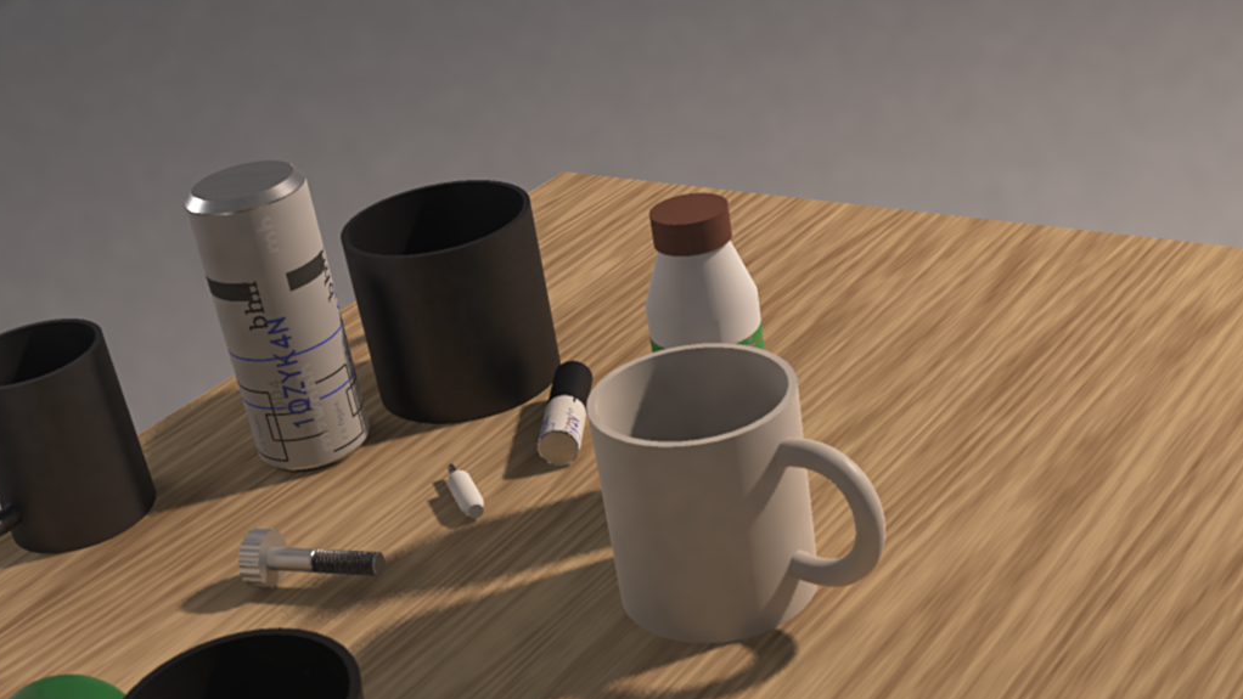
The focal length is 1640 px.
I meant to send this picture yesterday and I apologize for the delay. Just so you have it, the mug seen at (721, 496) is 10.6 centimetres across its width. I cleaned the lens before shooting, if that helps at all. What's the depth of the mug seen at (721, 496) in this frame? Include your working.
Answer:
Physical span ~ 10.6 cm (your figure)
Edge pixels: (606, 511), (856, 466)
Apparent span = sqrt((856 - 606)**2 + (511 - 466)**2) = 254 px
Distance = focal length * physical span / apparent span = 1640 * 10.6 / 254 = 68.4 cm
